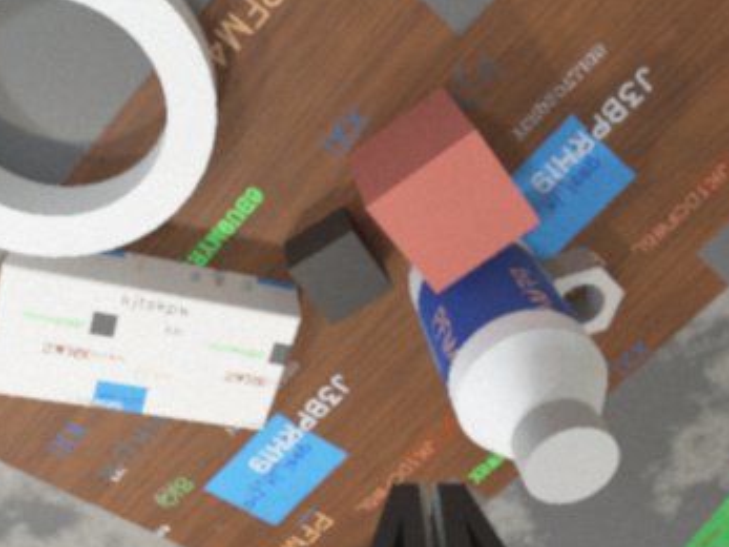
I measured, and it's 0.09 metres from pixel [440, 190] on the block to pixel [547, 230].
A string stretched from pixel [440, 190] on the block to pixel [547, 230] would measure 0.09 metres.
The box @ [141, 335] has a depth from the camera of 0.31 metres.
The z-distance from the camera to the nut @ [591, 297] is 0.36 metres.
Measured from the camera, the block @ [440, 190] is 0.28 metres away.
